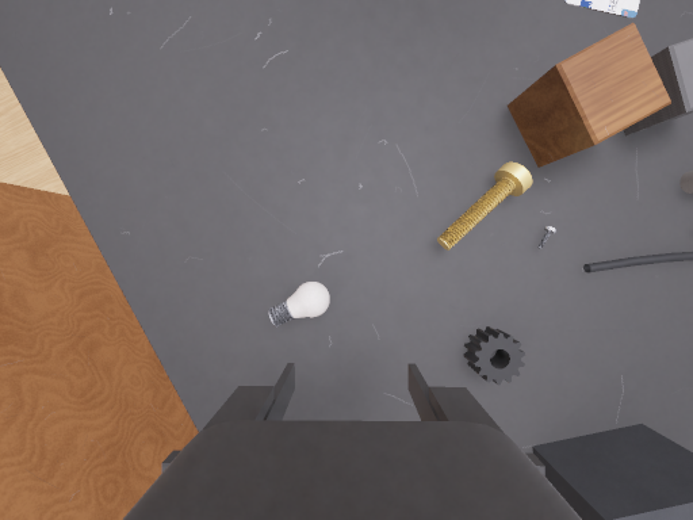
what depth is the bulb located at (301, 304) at 7.5 in
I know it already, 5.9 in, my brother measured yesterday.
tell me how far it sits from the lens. 5.9 in
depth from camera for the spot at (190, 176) 6.4 in
